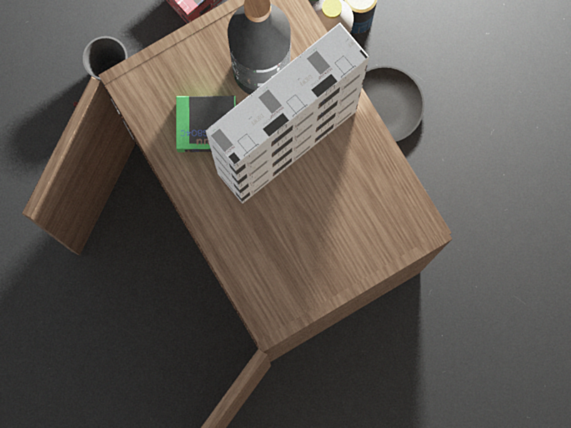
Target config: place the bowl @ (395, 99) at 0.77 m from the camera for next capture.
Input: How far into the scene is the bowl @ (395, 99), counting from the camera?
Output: about 2.34 m
